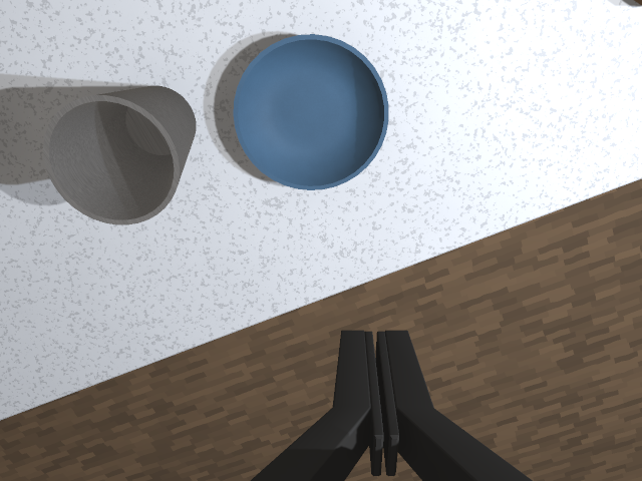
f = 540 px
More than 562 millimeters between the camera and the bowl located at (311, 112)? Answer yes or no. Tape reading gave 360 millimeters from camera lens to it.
no

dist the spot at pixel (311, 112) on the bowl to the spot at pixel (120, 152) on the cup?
Straight line: 127 millimeters.

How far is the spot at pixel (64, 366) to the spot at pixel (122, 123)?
It comes to 224 millimeters.

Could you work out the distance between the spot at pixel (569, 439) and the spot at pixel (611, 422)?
Straight line: 111 millimeters.

